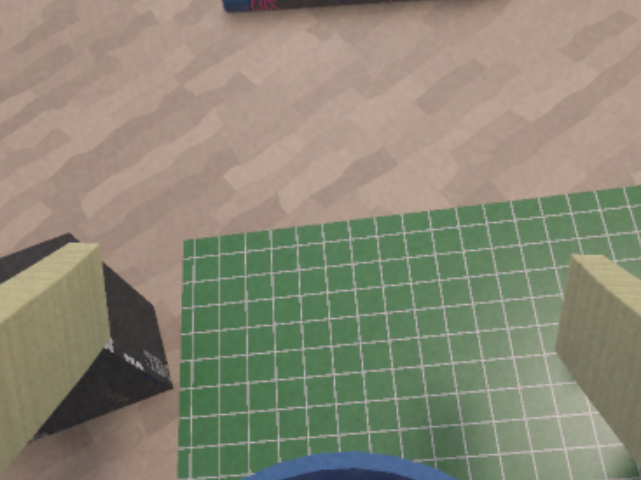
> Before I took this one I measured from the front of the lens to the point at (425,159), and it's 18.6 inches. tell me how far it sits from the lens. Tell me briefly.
The depth of the point at (425,159) is 18.6 inches.
